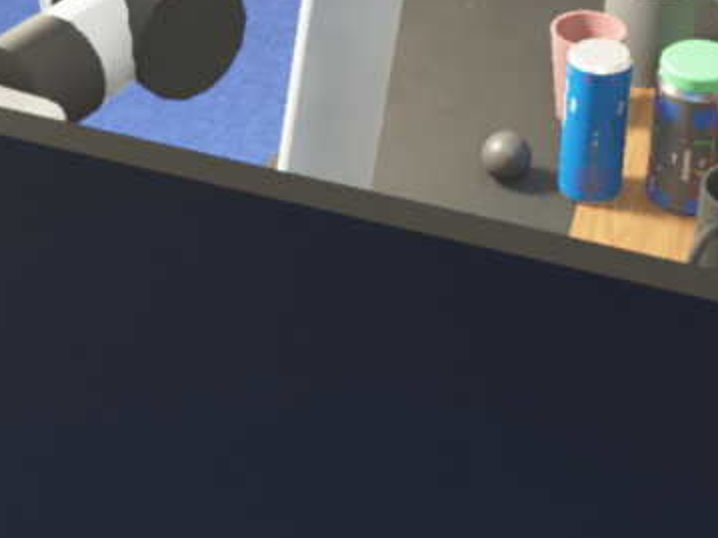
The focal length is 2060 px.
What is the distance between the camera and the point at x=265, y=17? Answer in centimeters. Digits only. 322.3
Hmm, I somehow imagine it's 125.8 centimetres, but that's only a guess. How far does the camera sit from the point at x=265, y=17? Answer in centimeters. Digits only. 322.3
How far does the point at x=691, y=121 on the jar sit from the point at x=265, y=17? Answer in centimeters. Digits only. 164.9
